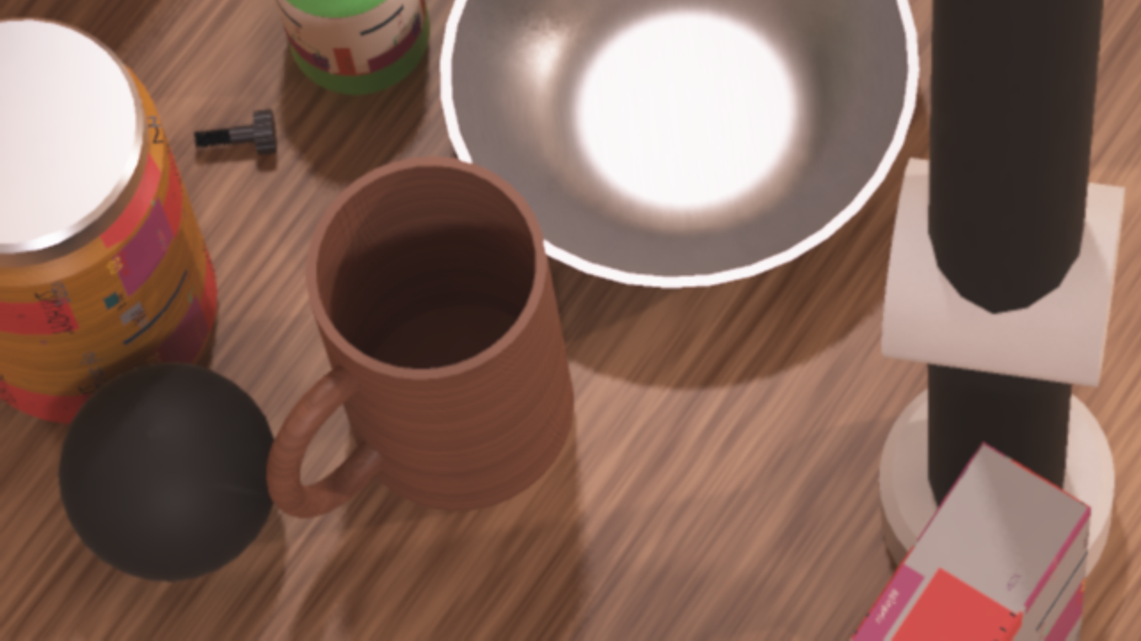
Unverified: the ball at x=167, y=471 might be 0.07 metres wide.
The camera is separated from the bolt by 1.48 metres.
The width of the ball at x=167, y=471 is 0.06 metres.
